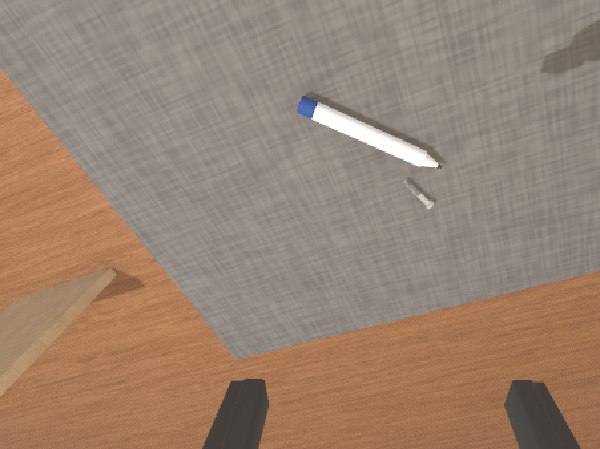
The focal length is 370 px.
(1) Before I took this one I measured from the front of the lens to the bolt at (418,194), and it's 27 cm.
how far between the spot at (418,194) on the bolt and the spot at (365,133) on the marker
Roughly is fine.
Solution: 6 cm
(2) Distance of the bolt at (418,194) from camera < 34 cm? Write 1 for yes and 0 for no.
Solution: 1
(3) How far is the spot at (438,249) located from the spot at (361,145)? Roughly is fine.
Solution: I get 11 cm.
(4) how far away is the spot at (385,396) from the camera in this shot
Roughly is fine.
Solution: That's 113 cm.
